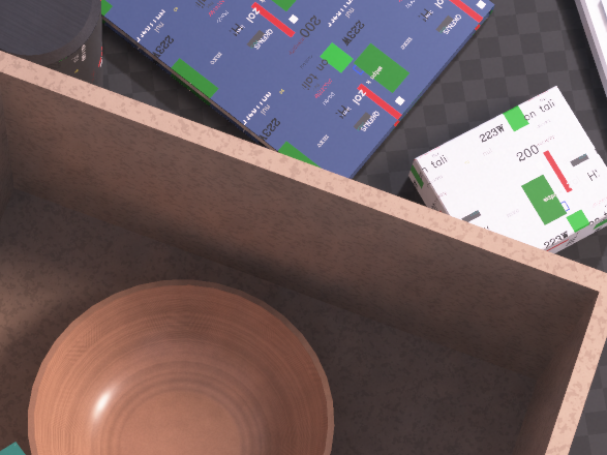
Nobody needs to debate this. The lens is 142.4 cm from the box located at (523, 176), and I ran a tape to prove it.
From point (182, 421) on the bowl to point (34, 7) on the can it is 25.5 cm.
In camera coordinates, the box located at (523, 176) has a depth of 142.4 cm.
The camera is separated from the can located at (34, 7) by 131.5 cm.
